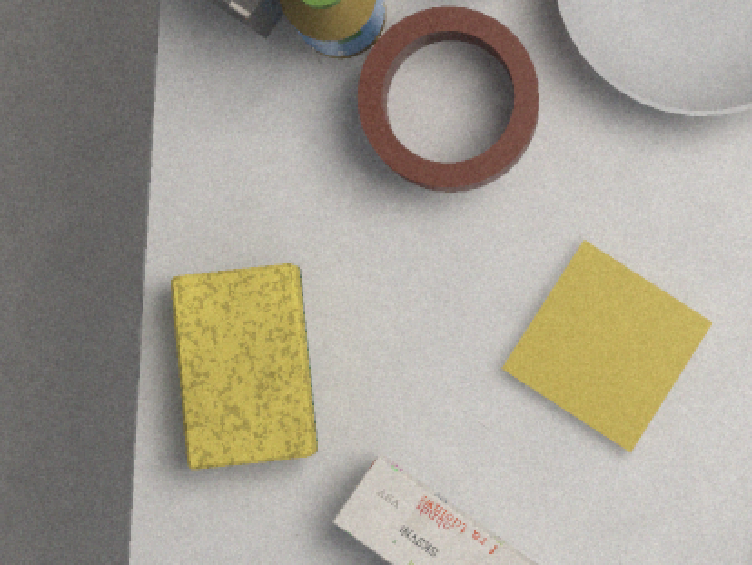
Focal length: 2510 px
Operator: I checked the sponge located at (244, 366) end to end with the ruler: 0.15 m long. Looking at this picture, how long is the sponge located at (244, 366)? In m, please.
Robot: 0.15 m
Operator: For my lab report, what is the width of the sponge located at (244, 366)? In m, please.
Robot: 0.1 m
